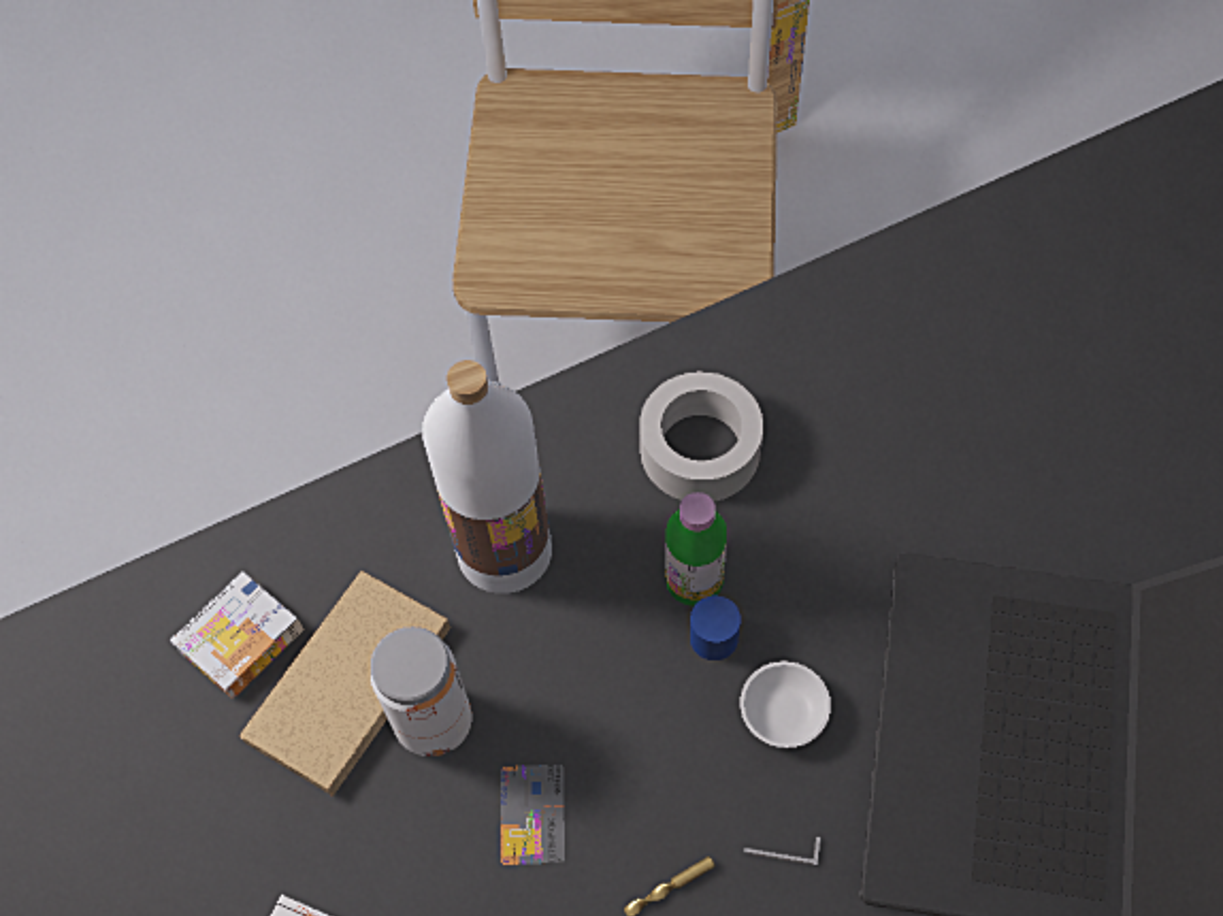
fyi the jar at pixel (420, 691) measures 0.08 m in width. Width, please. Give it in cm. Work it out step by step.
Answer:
True size = 8.0 cm (from the question)
No estimate is needed, so the answer is 8.0 cm.
